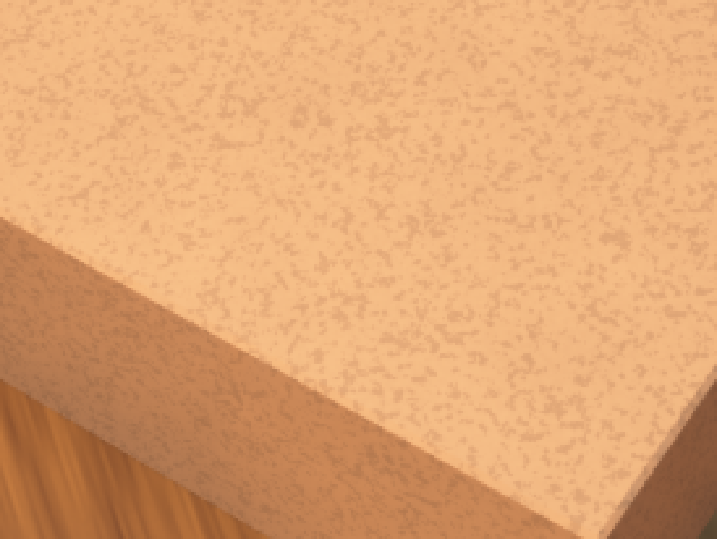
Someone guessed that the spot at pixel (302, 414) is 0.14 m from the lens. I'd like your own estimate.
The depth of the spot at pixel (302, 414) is 0.252 m.
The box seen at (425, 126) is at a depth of 0.266 m.
